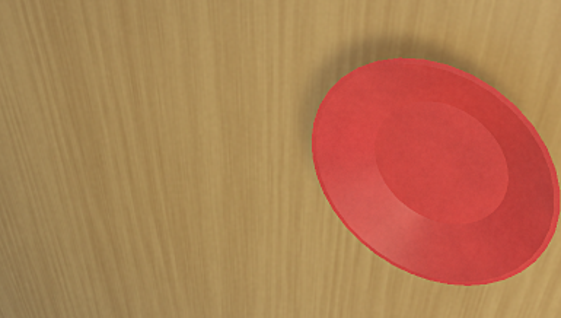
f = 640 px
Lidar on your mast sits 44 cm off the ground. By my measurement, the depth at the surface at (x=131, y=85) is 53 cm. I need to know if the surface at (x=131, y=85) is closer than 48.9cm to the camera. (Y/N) N
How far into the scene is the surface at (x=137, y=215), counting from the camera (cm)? 62.8cm
